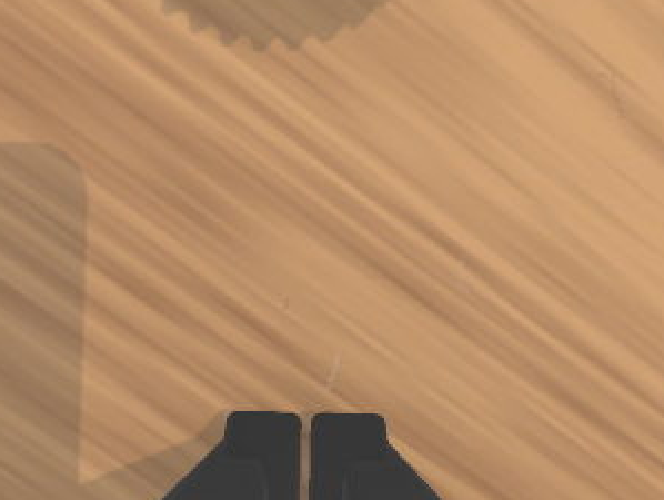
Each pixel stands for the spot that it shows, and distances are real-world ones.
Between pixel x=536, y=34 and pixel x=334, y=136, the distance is 20 millimeters.
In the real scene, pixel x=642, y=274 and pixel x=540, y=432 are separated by 19 millimeters, point to point.
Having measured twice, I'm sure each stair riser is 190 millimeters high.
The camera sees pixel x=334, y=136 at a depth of 94 millimeters.
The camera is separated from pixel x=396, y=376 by 101 millimeters.
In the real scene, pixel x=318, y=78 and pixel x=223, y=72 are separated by 9 millimeters, point to point.
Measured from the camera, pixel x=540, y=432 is 104 millimeters away.
